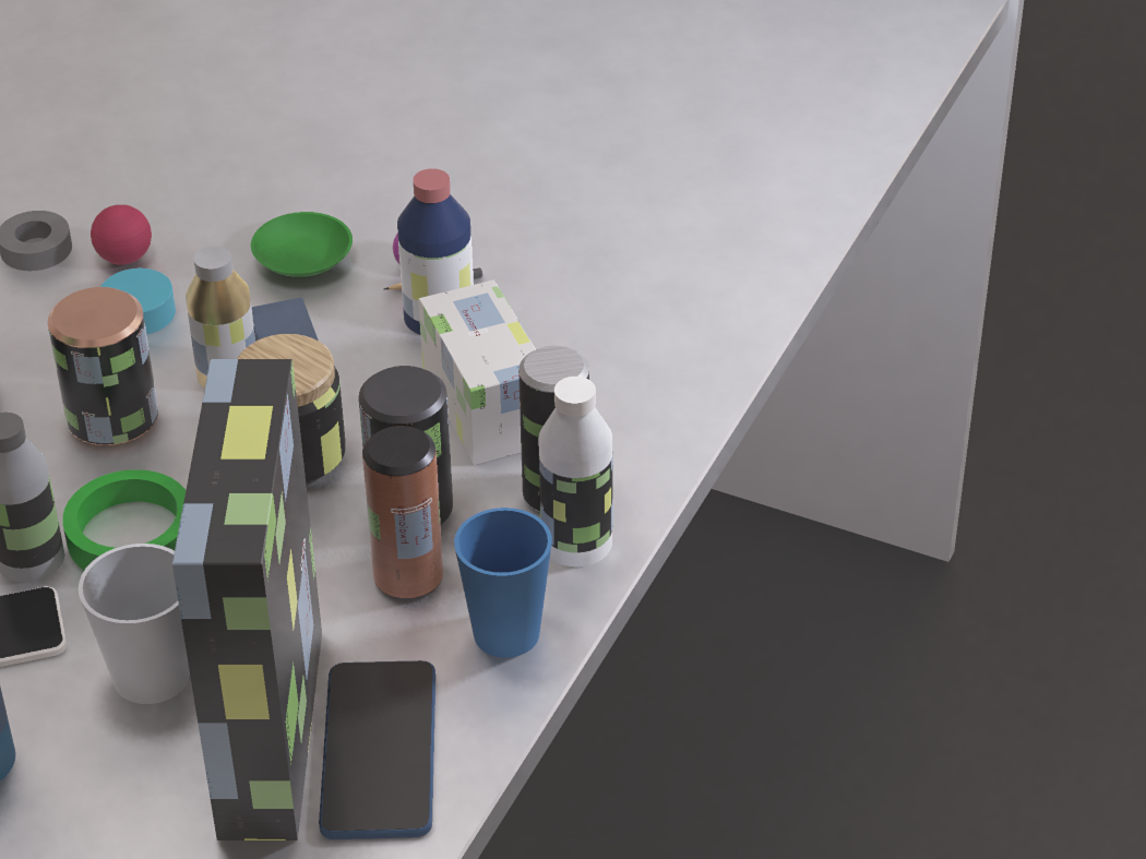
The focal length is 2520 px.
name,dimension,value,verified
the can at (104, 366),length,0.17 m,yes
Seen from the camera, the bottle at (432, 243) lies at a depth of 2.79 m.
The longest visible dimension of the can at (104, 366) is 0.17 m.
